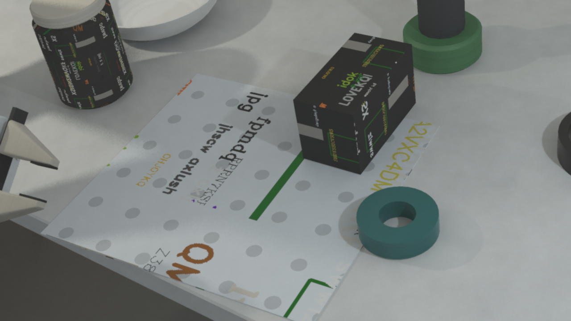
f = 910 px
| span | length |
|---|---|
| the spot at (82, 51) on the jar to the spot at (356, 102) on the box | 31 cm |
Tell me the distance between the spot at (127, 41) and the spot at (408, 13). 33.7 cm.
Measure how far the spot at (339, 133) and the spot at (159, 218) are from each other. 18.4 cm.
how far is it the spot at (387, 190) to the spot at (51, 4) 40.8 cm.
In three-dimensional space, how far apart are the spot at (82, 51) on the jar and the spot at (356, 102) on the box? 31 cm.
